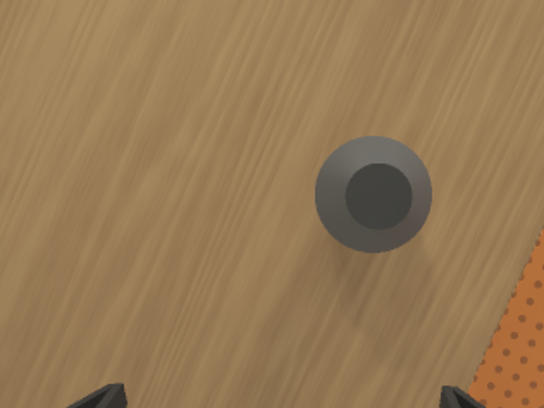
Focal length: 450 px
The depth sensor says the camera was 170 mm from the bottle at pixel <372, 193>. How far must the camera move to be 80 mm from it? 90 mm
